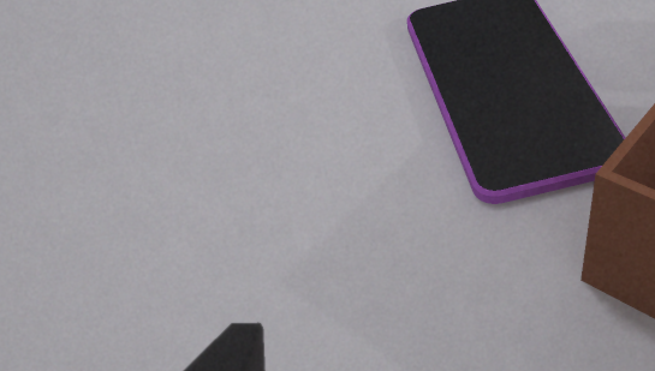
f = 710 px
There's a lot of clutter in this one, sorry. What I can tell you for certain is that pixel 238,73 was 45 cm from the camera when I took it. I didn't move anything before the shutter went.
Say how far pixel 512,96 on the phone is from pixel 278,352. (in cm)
18.3
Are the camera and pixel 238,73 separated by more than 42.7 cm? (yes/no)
yes
